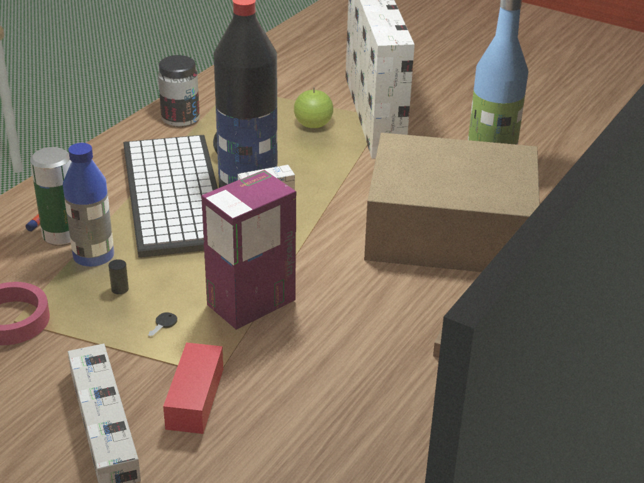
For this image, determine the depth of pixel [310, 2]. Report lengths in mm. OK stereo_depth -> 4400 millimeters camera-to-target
4400 millimeters
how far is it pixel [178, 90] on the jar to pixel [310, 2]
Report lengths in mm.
2743 millimeters
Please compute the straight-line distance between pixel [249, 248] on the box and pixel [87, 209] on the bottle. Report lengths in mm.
250 millimeters
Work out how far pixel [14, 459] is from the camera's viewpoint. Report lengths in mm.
1201 millimeters
